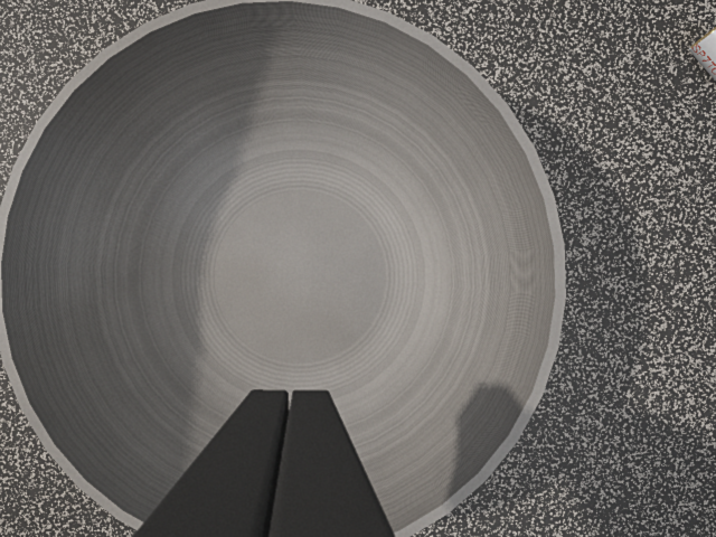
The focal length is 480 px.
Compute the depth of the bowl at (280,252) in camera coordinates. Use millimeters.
~189 millimetres.
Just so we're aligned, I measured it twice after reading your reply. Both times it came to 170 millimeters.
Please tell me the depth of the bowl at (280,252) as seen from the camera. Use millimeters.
170 millimetres.
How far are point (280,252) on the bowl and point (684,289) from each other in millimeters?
~142 millimetres.
